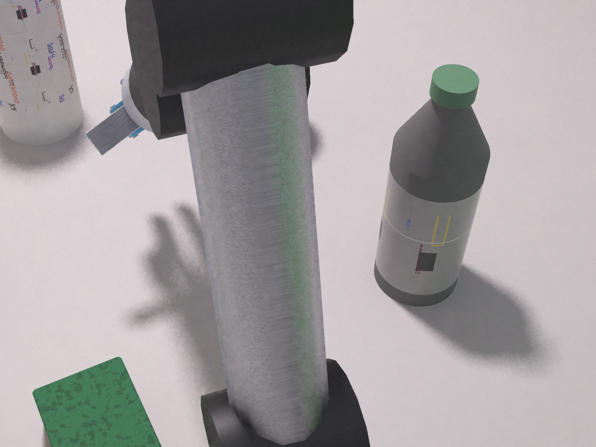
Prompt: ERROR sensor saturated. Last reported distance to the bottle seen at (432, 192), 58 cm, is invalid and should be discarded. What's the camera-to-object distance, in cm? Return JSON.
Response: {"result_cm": 57.7}

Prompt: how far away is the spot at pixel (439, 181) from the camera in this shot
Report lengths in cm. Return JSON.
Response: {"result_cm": 56.9}

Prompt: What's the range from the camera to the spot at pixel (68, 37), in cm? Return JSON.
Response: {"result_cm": 89.4}

